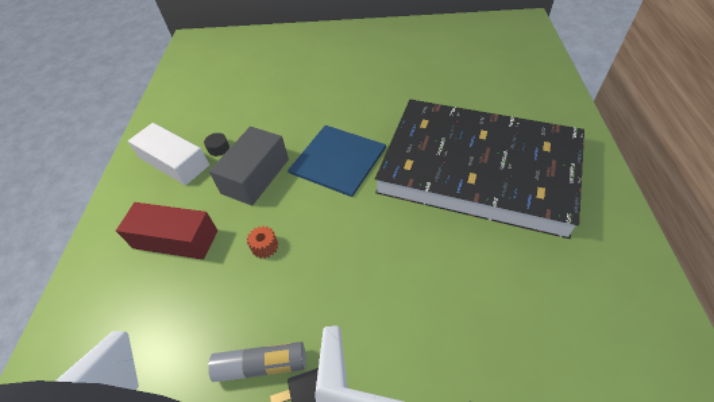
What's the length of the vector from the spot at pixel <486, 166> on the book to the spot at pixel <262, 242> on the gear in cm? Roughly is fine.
23 centimetres.
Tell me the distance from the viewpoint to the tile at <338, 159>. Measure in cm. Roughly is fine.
45 centimetres.
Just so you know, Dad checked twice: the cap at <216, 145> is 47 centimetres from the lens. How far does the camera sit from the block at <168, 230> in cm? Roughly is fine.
38 centimetres.
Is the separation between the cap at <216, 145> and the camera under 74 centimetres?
Yes.
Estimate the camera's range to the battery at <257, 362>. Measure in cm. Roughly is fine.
31 centimetres.
